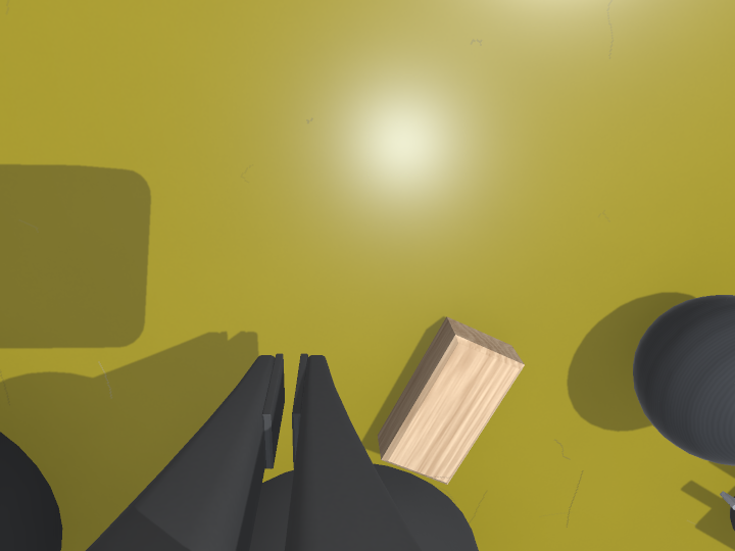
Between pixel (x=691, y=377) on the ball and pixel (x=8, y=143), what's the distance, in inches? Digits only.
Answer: 6.7
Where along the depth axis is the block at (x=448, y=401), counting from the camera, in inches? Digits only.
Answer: 6
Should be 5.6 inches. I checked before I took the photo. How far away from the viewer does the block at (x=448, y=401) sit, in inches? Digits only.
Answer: 5.6
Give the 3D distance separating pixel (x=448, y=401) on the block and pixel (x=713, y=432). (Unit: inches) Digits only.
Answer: 2.3
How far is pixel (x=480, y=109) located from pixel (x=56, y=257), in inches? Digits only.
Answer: 4.1
